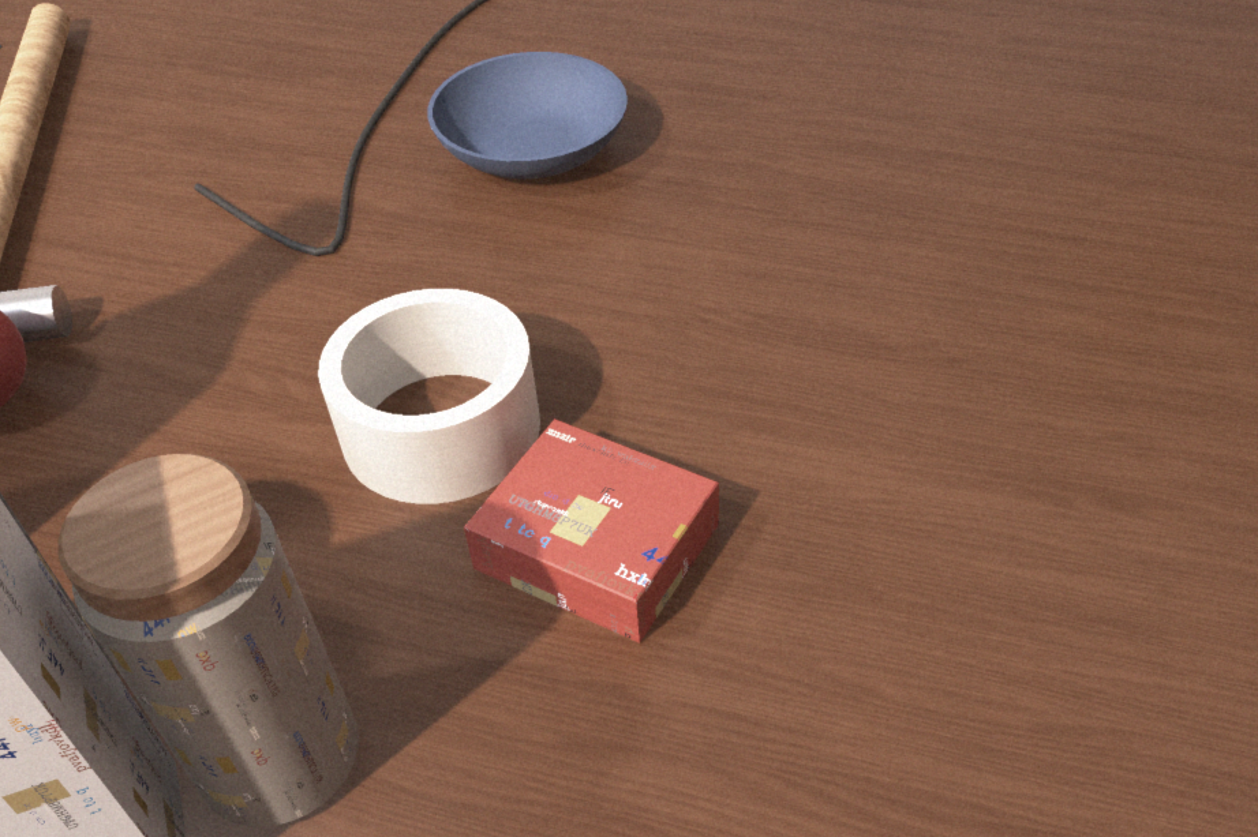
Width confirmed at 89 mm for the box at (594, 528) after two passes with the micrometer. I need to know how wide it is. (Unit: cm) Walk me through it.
True span: about 8.9 cm (as stated)
No estimate is needed, so the answer is 8.9 cm.
